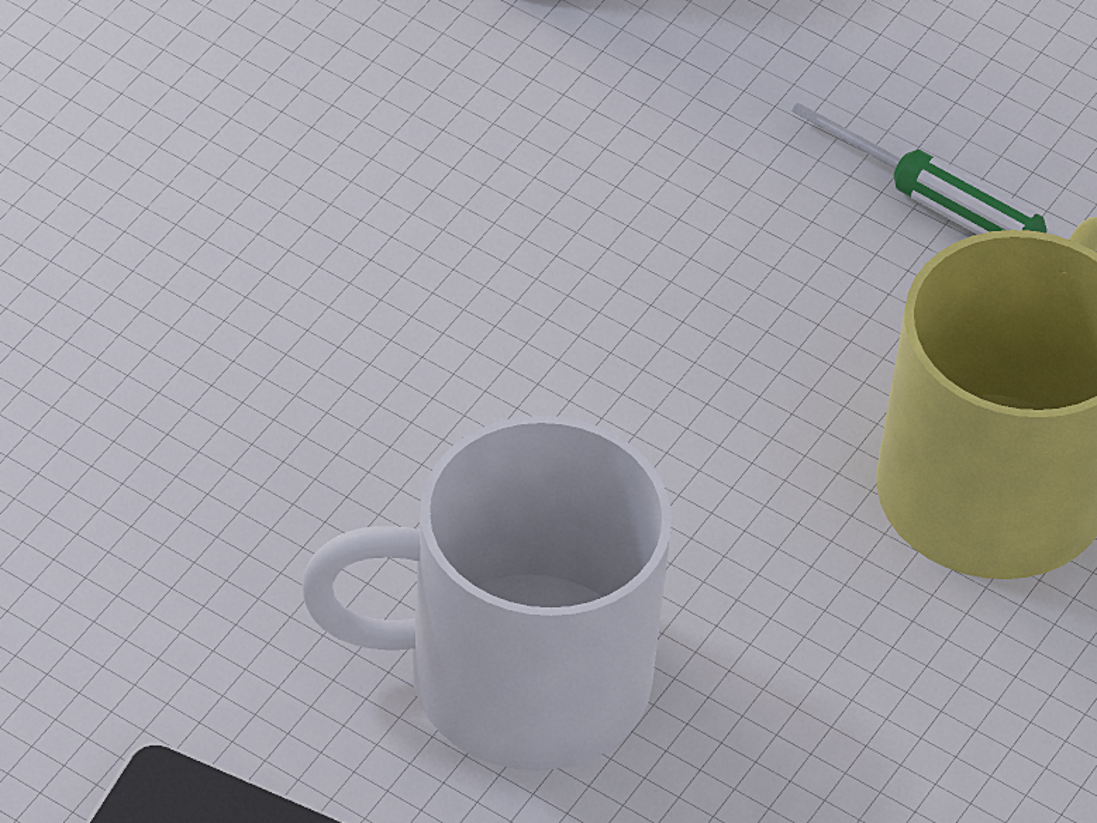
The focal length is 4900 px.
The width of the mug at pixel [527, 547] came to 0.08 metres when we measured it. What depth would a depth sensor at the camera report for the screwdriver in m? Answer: 1.36 metres.
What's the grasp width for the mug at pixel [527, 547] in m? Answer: 0.08 metres.
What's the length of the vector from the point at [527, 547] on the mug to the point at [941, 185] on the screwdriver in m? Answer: 0.18 metres.
